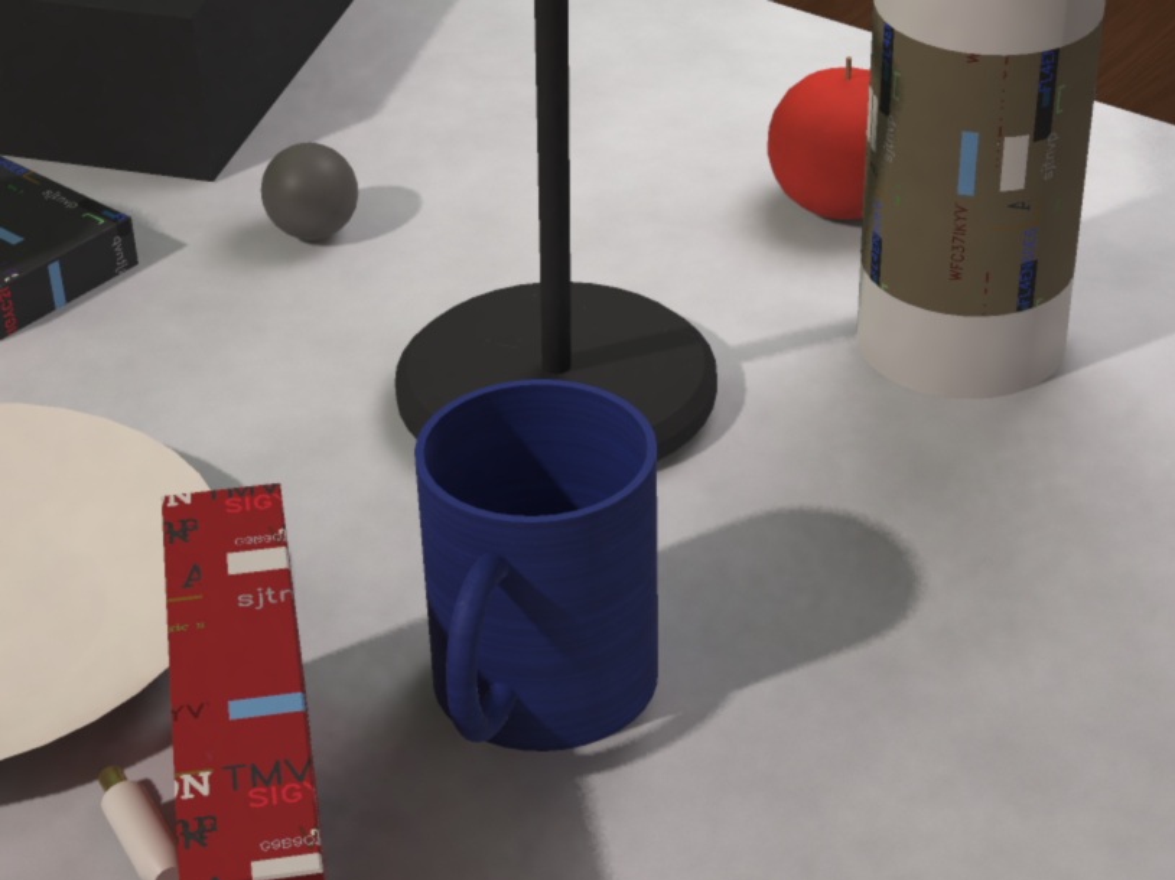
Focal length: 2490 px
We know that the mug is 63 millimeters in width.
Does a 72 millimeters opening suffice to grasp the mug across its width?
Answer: Yes
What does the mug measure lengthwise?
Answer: 103 millimeters
